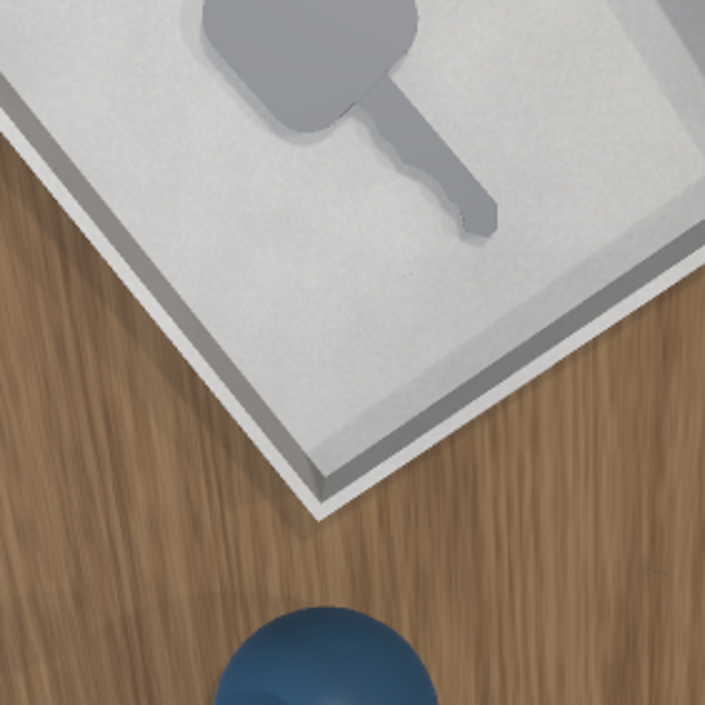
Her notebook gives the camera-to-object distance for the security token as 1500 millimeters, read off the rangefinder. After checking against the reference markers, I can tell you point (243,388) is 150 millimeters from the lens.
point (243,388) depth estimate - 150 millimeters
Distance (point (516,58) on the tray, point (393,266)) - 34 millimeters
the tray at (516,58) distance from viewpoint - 141 millimeters
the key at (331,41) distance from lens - 138 millimeters
